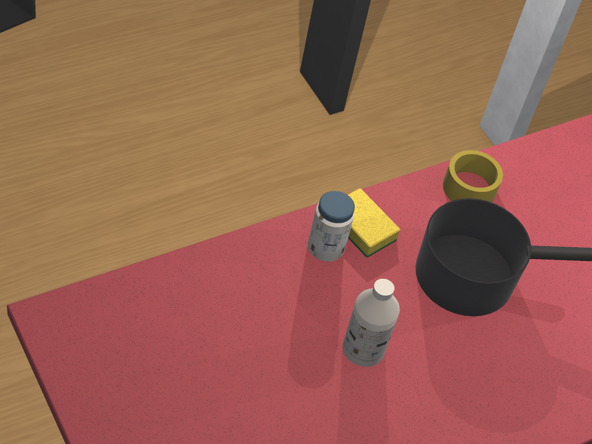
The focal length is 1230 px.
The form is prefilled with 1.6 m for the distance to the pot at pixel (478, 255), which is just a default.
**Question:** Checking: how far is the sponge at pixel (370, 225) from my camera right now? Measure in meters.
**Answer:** 2.02 m

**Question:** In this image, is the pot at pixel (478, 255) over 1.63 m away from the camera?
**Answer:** yes

